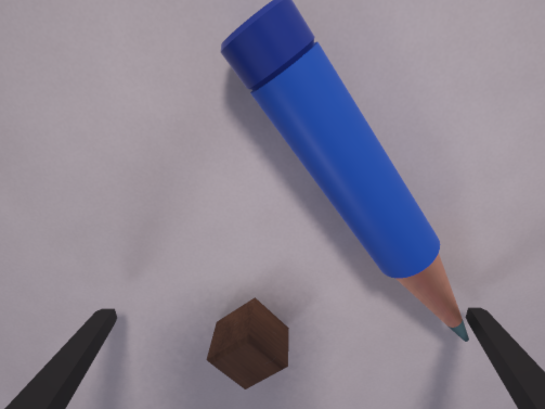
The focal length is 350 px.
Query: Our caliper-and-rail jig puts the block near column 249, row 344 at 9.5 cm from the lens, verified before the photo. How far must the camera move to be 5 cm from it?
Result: 4.5 cm
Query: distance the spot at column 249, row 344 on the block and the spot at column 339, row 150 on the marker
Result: approx. 5.9 cm
